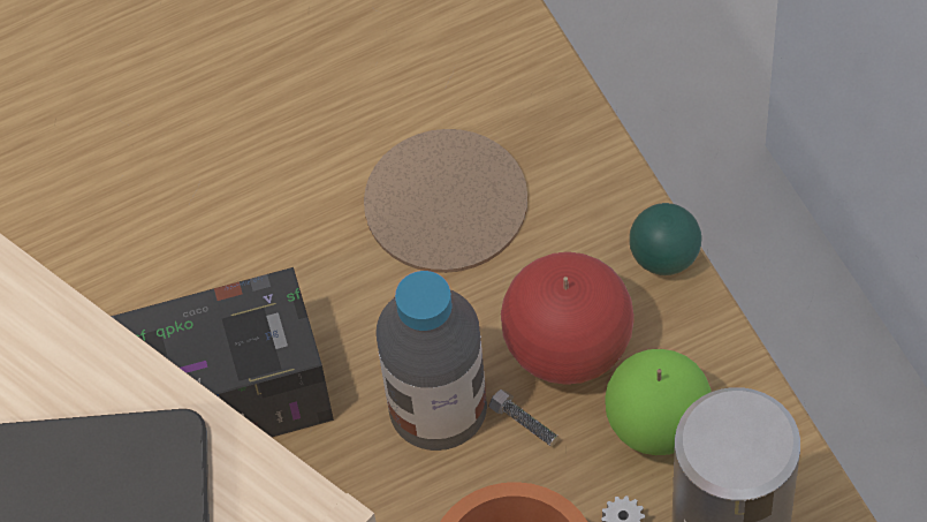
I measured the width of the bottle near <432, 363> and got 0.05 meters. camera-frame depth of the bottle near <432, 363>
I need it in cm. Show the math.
Actual size = 5.0 cm (given)
Edge pixels: (382, 366), (481, 355)
Apparent size = sqrt((481 - 382)**2 + (366 - 355)**2) = 100 px
Focal length ~ 2700 px
Distance = focal length * actual size / apparent size = 2700 * 5.0 / 100 = 135.0 cm
